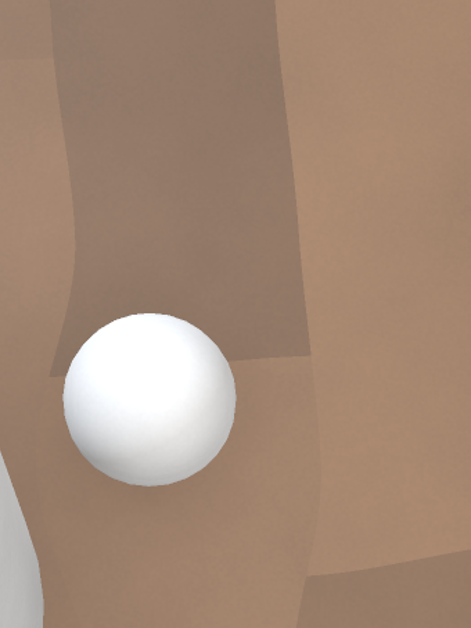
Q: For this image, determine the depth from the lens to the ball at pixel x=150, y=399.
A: about 12.3 inches
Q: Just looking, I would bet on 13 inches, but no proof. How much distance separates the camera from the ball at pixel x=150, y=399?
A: about 12.3 inches
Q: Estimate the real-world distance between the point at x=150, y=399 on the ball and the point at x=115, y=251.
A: about 1.9 inches
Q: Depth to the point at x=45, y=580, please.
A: about 13.1 inches
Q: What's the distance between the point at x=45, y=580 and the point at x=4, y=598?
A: about 2.7 inches
